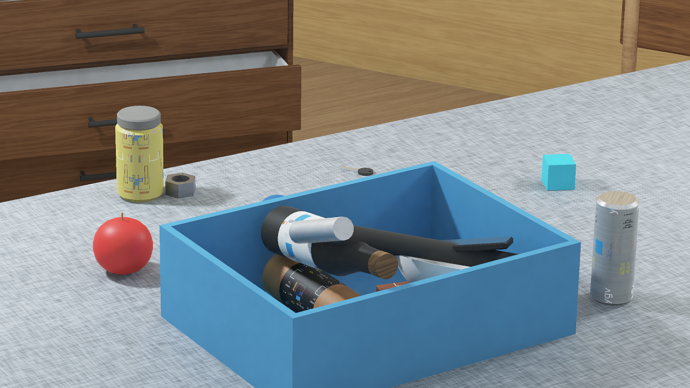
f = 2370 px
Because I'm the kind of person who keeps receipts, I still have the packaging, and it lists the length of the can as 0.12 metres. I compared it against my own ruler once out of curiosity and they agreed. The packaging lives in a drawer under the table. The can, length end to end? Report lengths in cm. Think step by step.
True size ≈ 12.0 cm (given)
Answer: 12.0 cm
